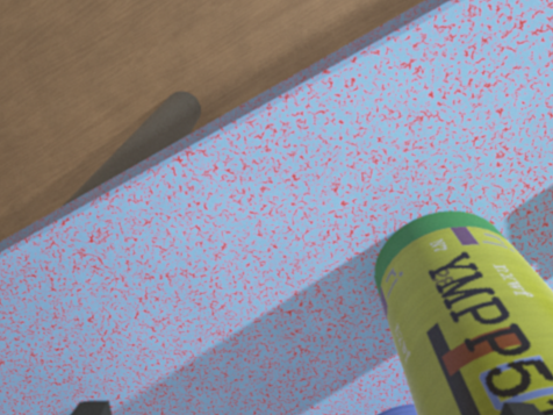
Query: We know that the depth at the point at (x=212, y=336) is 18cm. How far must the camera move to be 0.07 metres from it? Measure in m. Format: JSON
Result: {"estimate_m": 0.11}
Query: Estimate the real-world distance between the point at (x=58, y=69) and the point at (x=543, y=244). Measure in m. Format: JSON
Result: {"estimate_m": 0.827}
